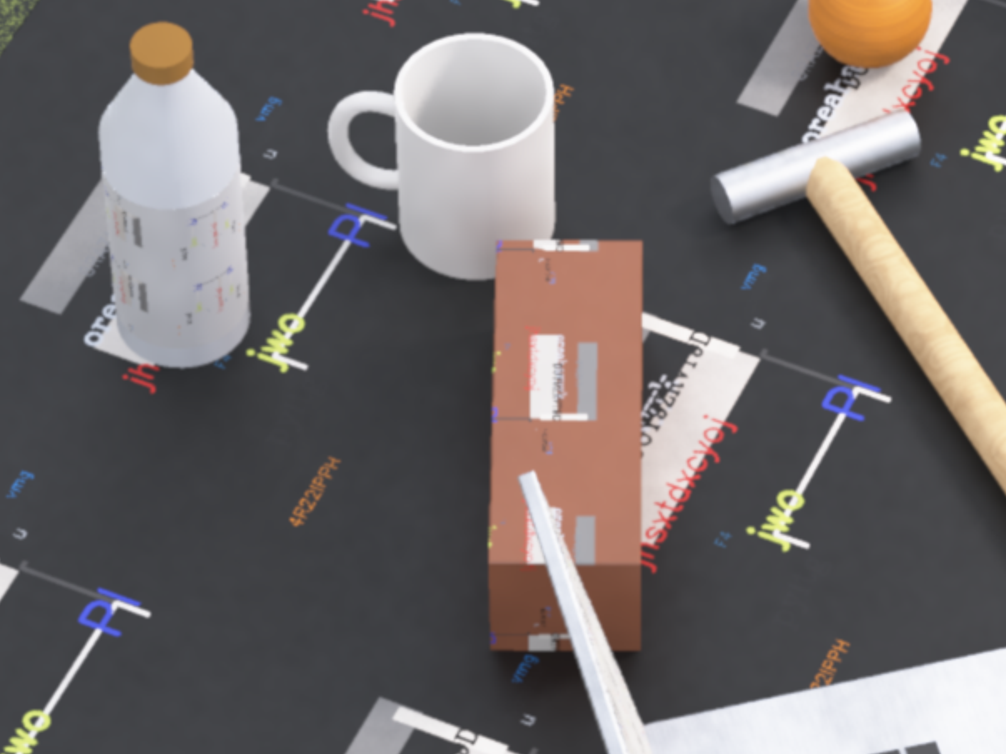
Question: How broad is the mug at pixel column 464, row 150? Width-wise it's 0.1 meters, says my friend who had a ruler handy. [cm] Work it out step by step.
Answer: Actual size = 10.0 cm (your figure)
So the width is 10.0 cm.
